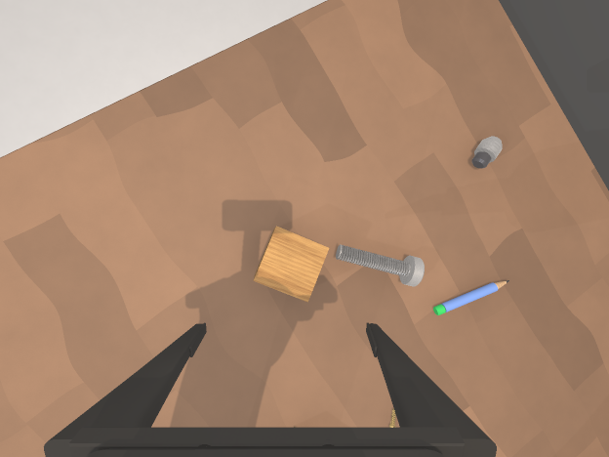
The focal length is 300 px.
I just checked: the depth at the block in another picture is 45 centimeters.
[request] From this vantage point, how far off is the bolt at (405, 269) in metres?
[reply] Approximately 0.304 m
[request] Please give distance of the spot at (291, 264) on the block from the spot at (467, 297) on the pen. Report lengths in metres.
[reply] Approximately 0.204 m
